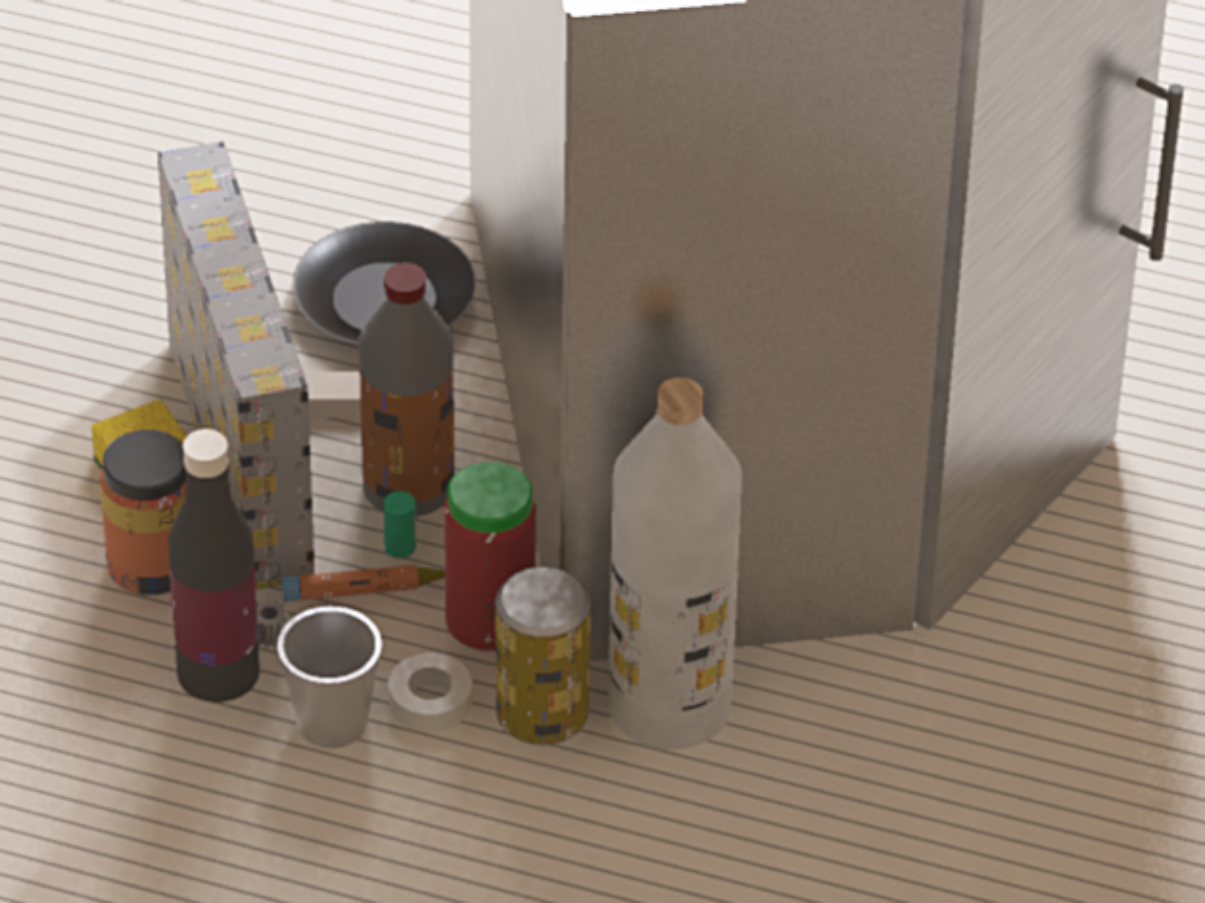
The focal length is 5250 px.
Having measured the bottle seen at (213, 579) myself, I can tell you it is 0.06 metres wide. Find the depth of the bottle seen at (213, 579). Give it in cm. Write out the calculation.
Physical span = 6.0 cm (as stated)
Edges: (169, 568), (254, 564)
Span in pixels = √((254 − 169)² + (568 − 564)²) = 85 px
Depth = focal length × physical span ÷ span in pixels = 5250 × 6.0 ÷ 85 = 370.6 cm
